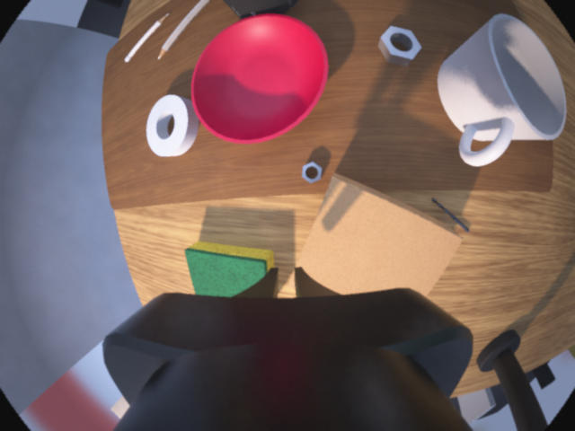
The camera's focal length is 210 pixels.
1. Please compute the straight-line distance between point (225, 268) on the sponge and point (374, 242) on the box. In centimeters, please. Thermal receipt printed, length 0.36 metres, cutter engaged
around 14.4 cm
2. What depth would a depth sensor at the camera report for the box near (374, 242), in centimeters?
around 14.4 cm
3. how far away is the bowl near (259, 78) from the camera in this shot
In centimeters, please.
around 16.4 cm
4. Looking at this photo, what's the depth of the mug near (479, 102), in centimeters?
around 8.4 cm
